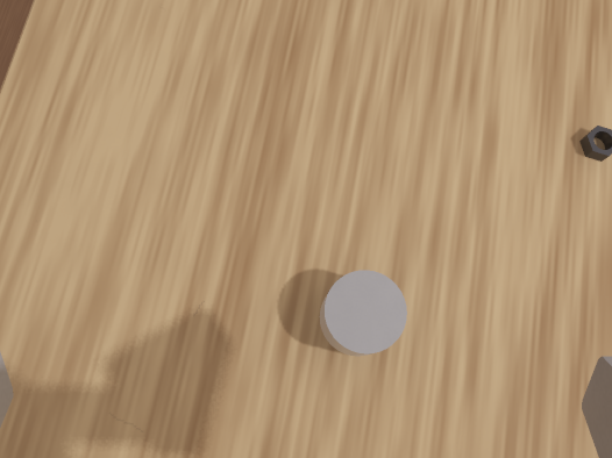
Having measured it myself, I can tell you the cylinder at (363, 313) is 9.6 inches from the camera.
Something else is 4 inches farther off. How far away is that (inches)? 13.6 inches
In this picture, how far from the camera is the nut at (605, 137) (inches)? 11.7 inches
